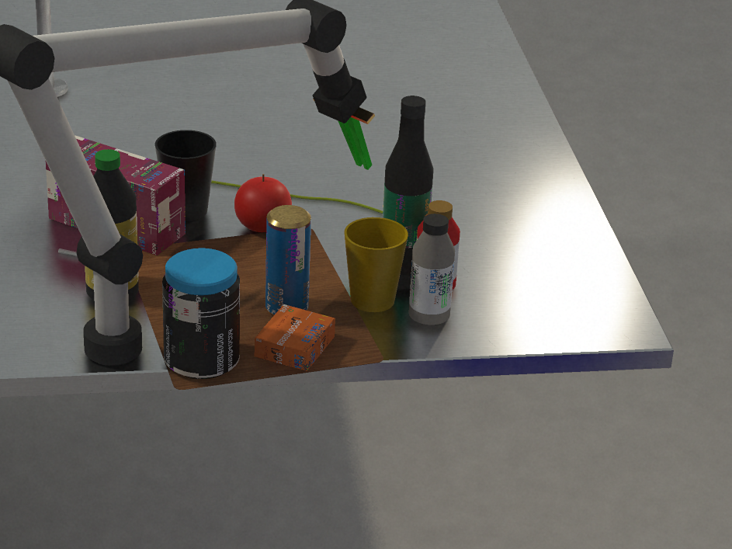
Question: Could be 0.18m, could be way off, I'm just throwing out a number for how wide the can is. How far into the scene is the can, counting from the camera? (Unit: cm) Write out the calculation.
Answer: True size: about 5.1 cm
Endpoints: (266, 259), (309, 260)
Size in the image = sqrt((309 - 266)^2 + (260 - 259)^2) = 43 px
Focal length: about 1800 px
Depth = focal length * true size / size in the image = 1800 * 5.1 / 43 = 213.5 cm
